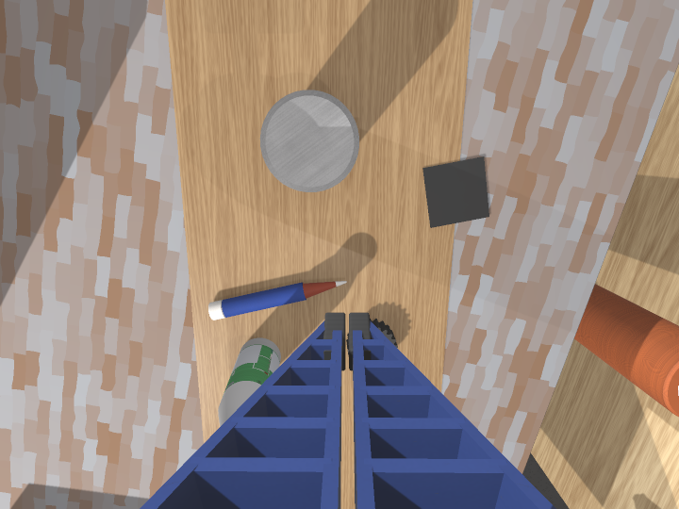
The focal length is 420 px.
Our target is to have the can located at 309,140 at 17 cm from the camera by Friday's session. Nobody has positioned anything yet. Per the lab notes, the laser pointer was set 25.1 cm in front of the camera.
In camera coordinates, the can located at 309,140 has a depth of 27.2 cm.
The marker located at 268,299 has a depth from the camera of 40.8 cm.
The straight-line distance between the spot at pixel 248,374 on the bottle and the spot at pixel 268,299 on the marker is 7.5 cm.
